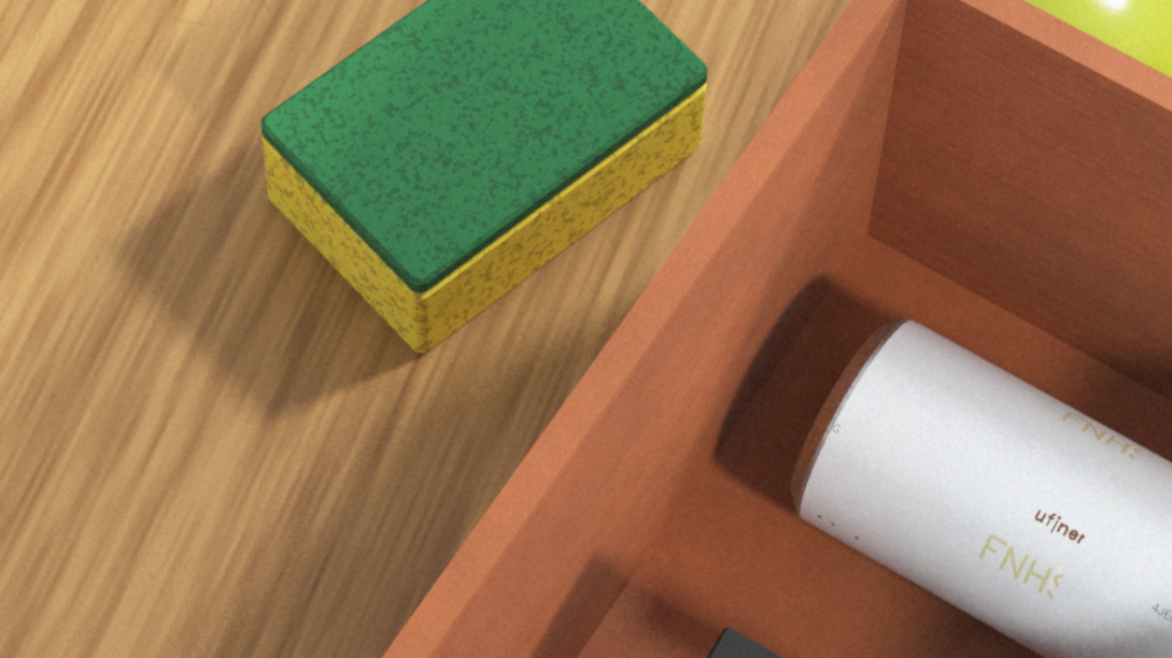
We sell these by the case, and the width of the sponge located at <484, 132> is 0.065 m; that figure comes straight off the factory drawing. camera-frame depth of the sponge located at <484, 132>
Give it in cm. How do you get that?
Actual size ~ 6.5 cm (as stated)
Edges: (402, 18), (571, 242)
Size in pixels = sqrt((571 - 402)**2 + (242 - 18)**2) = 281 px
Focal length ~ 3800 px
Distance = focal length * actual size / size in pixels = 3800 * 6.5 / 281 = 87.9 cm
